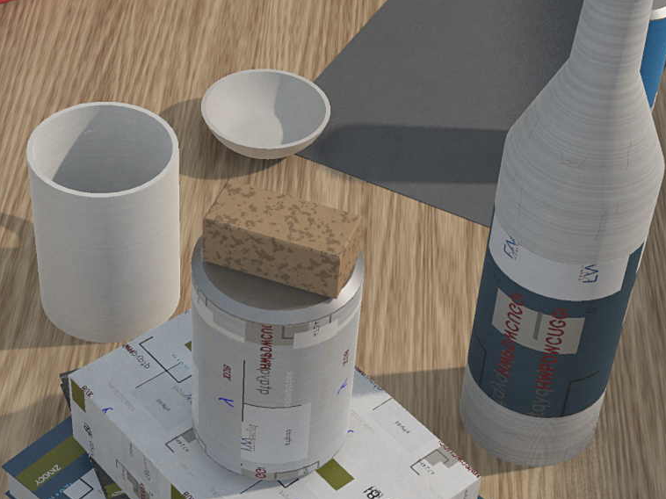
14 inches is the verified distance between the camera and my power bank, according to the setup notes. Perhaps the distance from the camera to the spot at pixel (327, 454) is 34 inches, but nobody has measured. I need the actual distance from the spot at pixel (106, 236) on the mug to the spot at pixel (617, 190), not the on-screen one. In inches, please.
Roughly 10.9 inches
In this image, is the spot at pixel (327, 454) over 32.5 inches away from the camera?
No
